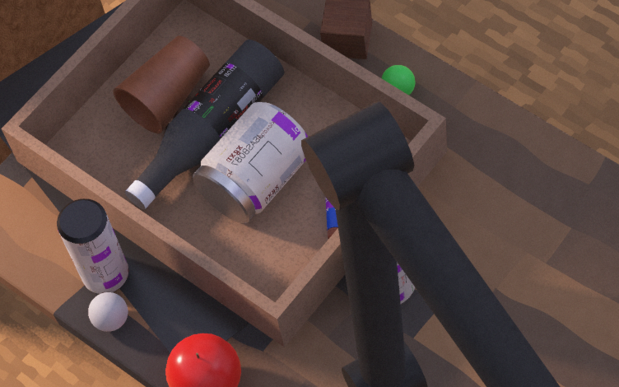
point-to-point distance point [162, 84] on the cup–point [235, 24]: 0.14 metres
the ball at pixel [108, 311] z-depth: 1.84 metres
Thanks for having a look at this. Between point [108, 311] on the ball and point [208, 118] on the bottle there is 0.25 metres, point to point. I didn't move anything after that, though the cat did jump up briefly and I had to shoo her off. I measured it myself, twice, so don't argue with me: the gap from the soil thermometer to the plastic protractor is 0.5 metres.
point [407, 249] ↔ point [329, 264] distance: 0.59 metres
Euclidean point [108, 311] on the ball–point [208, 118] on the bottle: 0.25 metres
